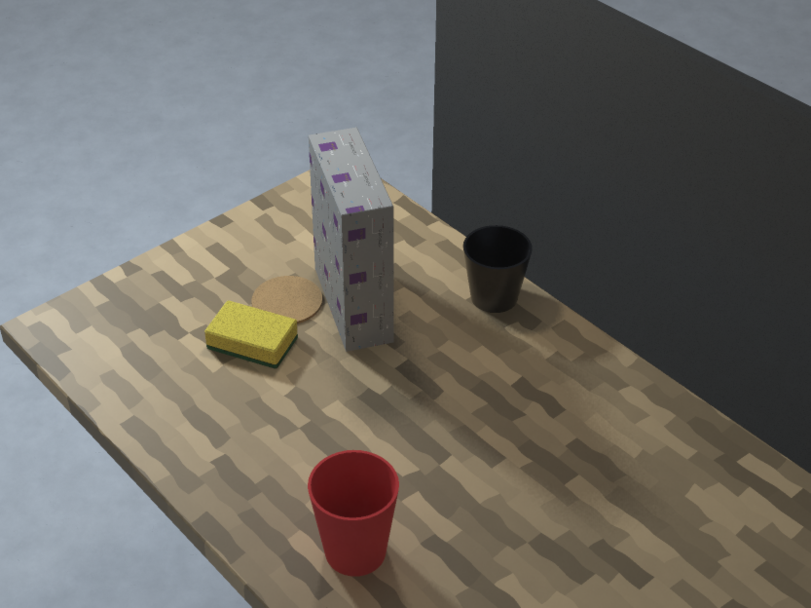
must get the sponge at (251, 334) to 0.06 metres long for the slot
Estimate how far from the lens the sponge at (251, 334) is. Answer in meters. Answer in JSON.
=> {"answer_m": 1.55}
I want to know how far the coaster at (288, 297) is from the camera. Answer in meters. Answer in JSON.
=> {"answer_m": 1.63}
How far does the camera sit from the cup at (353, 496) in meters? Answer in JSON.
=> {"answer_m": 1.34}
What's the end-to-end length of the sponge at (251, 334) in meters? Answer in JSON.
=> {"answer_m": 0.1}
